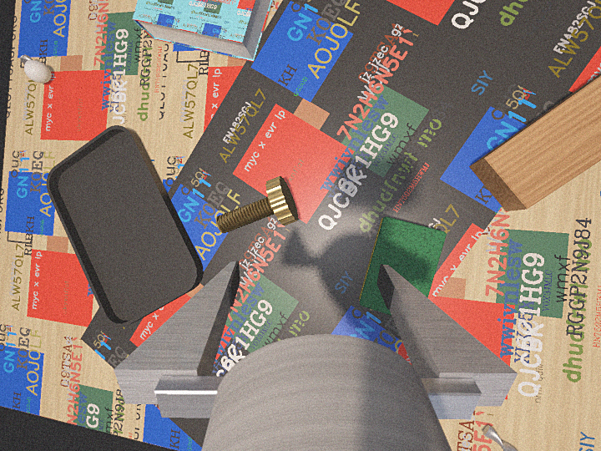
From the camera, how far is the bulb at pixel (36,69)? Roughly 35.4 cm.
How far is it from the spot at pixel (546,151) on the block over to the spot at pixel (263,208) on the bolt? Roughly 24.6 cm.
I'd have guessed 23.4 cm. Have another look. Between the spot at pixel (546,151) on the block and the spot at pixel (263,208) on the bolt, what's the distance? Roughly 24.6 cm.
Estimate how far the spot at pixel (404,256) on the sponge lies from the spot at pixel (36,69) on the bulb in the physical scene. Roughly 48.3 cm.
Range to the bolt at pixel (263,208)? Roughly 28.4 cm.
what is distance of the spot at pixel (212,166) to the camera Roughly 32.9 cm.
